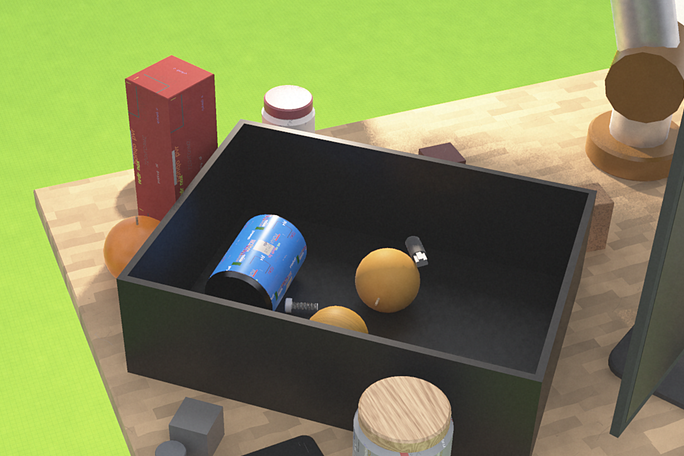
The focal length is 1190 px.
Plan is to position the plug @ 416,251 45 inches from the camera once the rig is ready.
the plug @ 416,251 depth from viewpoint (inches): 48.4
